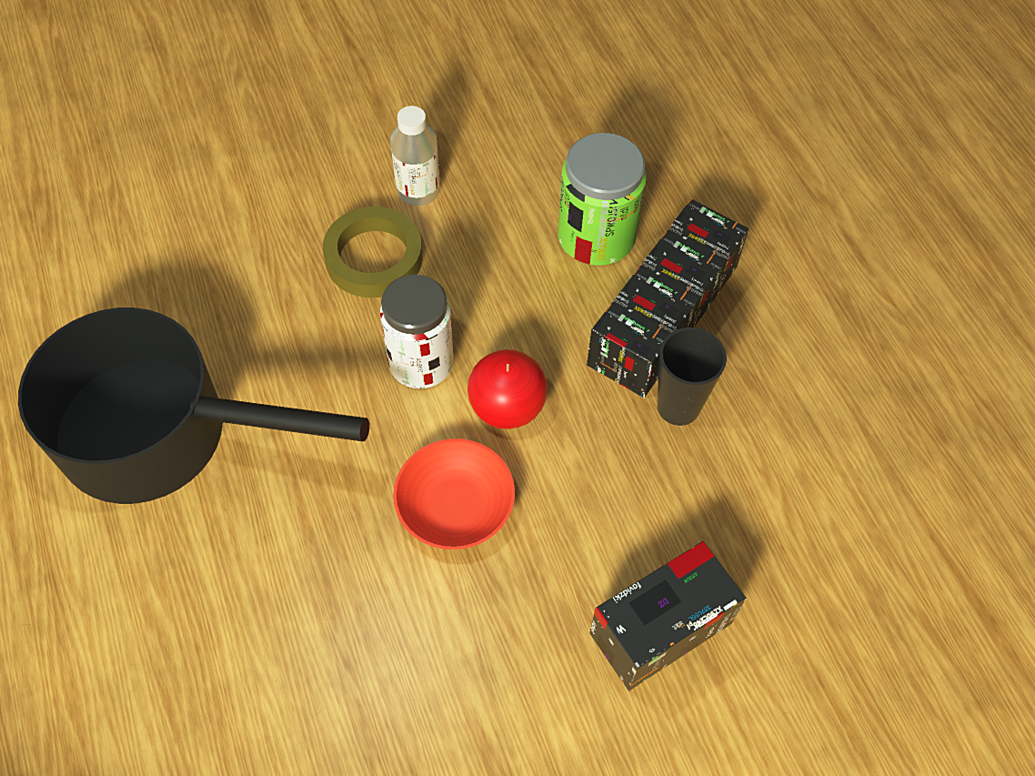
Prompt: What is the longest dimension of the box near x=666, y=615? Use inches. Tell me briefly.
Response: The overall length of the box near x=666, y=615 works out to 5.2 in.

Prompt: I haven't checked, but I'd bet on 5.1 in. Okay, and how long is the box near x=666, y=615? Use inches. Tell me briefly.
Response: The overall length of the box near x=666, y=615 works out to 5.2 in.

